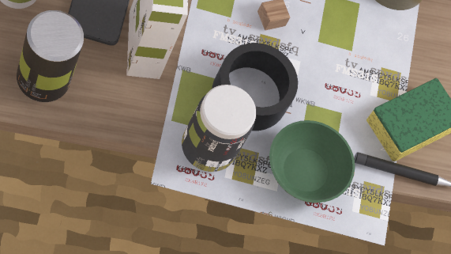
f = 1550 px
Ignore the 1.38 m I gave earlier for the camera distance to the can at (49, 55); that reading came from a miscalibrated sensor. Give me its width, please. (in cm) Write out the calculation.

Distance from the camera ≈ 179.6 cm
Edge pixels: (23, 48), (76, 64)
Size in pixels = √((76 − 23)² + (64 − 48)²) = 55 px
Real size = distance from the camera × size in pixels ÷ focal length = 179.6 × 55 ÷ 1550 = 6.4 cm
